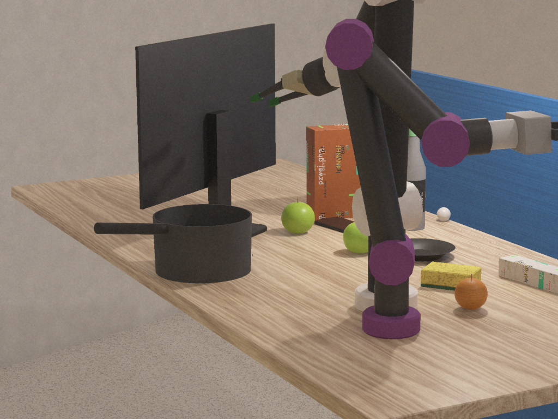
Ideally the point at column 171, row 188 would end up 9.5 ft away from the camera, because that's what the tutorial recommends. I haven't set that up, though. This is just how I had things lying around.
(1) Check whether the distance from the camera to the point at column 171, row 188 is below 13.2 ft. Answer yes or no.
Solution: yes
